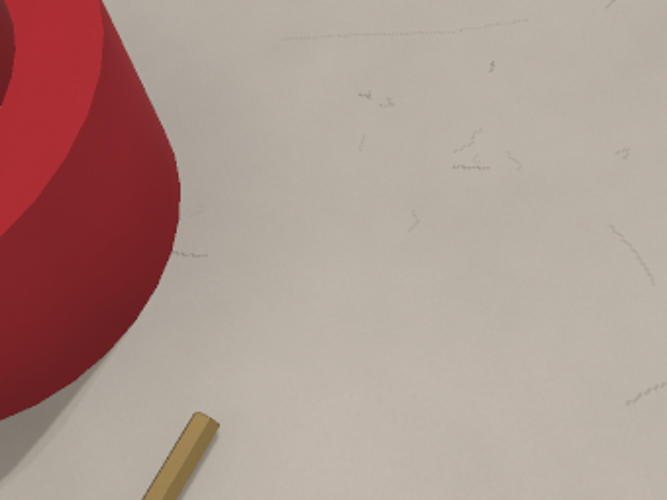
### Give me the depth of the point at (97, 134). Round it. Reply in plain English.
About 14 centimeters.

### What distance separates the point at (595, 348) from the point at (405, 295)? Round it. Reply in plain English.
Approximately 4 centimeters.

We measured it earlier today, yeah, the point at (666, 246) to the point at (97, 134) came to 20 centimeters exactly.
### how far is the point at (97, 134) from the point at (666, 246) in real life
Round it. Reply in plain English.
From what you told me, 20 centimeters.

